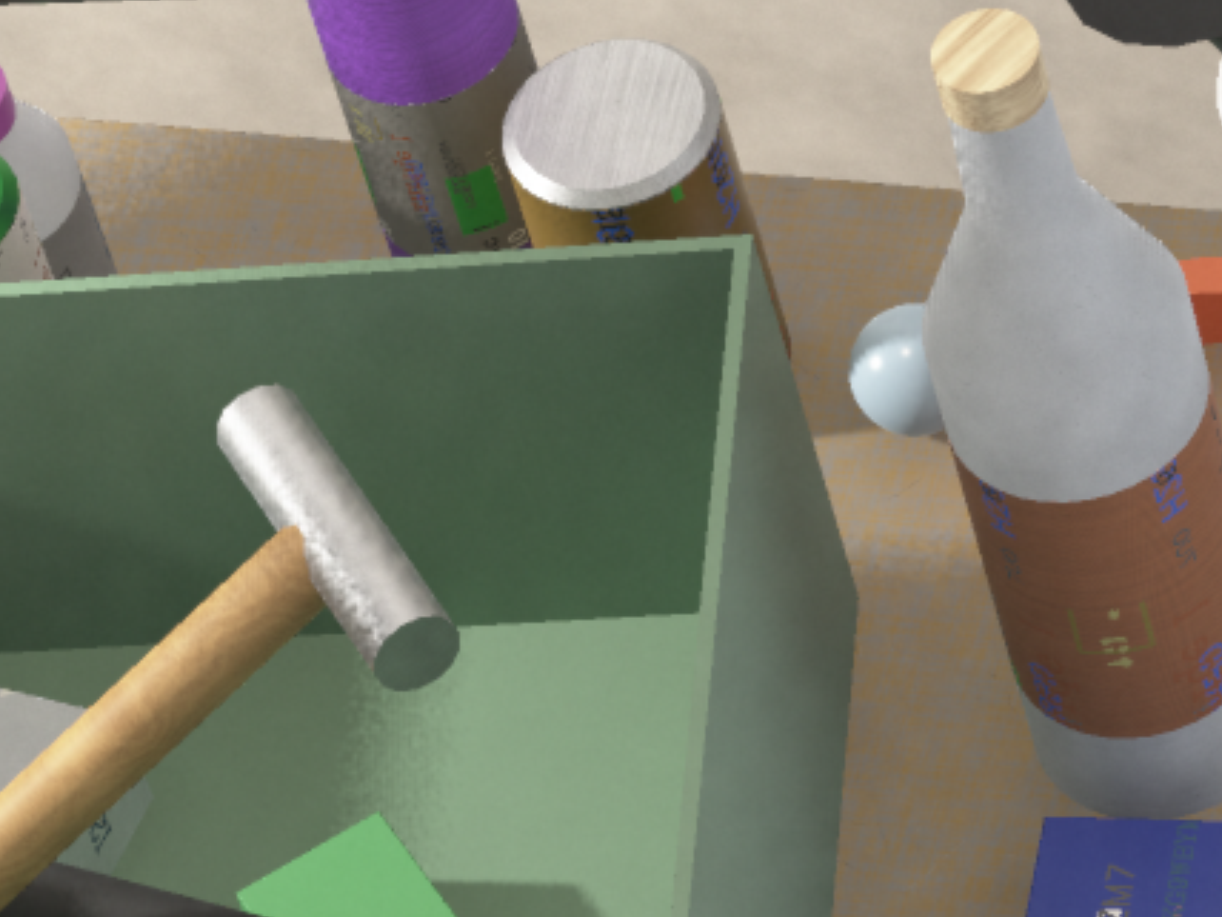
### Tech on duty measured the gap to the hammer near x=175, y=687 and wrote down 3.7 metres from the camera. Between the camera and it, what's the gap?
3.7 metres

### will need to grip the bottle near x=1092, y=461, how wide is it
approximately 0.09 metres

